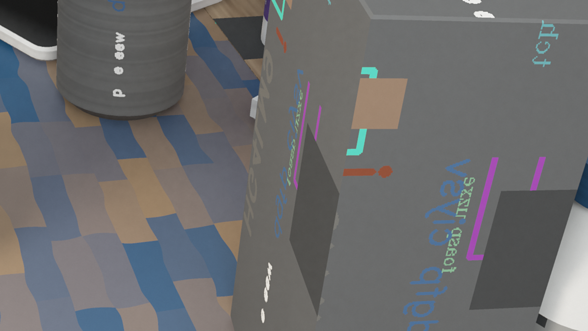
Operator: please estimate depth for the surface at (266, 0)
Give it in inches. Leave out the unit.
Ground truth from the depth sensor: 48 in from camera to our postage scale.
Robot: 24.9
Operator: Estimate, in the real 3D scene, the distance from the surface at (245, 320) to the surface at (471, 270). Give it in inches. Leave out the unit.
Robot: 4.6
